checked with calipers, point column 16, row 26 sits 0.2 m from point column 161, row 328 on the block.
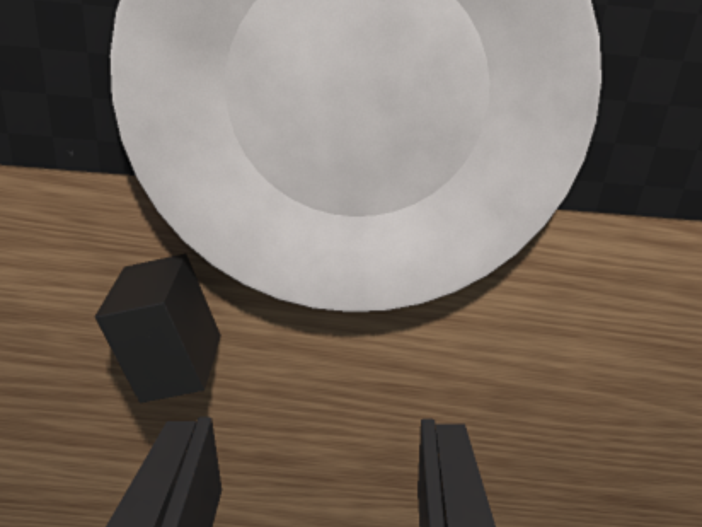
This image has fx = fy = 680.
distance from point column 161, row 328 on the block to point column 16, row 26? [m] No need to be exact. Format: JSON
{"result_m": 0.2}
